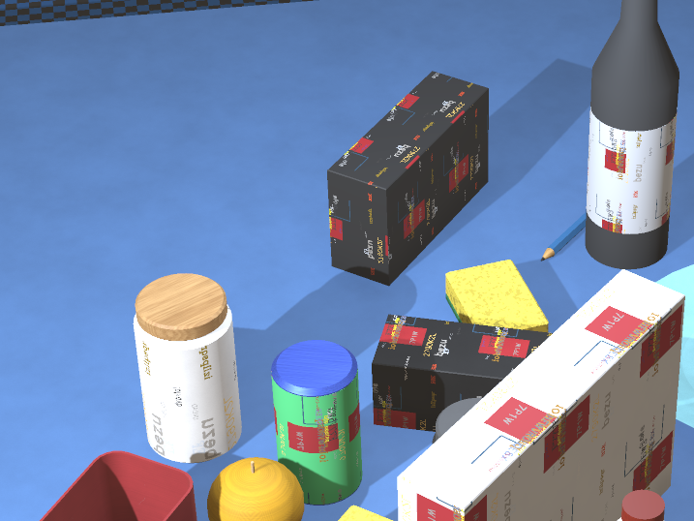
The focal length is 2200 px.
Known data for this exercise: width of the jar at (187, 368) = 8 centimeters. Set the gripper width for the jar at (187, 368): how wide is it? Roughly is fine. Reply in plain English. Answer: 8 centimeters wide.
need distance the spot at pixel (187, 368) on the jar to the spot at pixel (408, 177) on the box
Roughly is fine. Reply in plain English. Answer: I get 34 centimeters.
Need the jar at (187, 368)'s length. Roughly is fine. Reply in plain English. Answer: 17 centimeters.
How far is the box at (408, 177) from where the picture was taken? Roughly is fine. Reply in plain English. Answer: 209 centimeters from the camera.
